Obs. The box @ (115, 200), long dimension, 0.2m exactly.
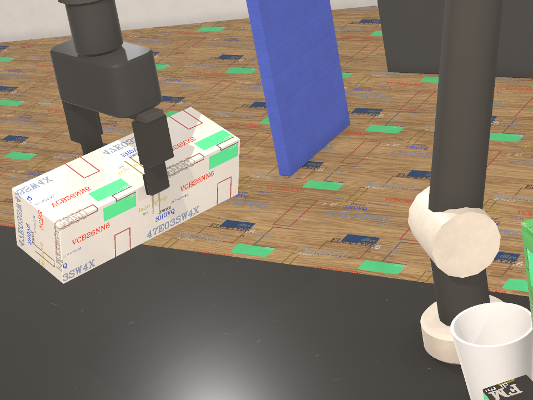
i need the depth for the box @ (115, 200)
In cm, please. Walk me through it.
Physical size ≈ 20.0 cm (as stated)
Edges: (17, 245), (239, 142)
Size in the image = sqrt((239 - 17)^2 + (245 - 142)^2) = 245 px
Focal length ≈ 1380 px
Depth = focal length * physical size / size in the image = 1380 * 20.0 / 245 = 112.7 cm
